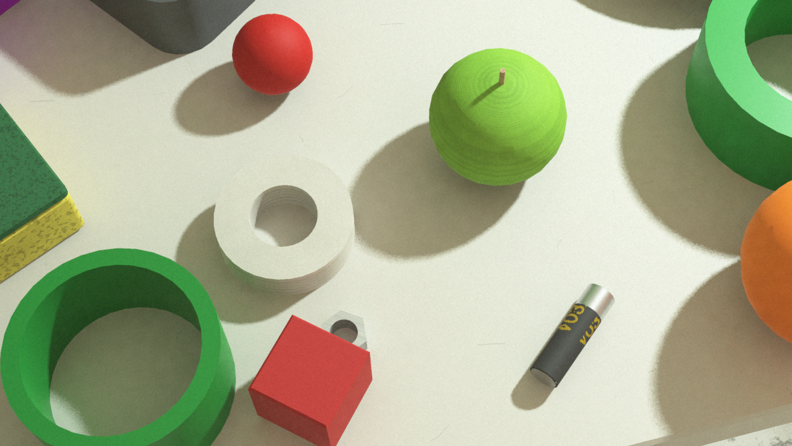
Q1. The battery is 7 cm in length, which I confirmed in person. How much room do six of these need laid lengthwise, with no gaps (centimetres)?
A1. 42cm

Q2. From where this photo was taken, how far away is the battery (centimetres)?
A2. 74.6cm

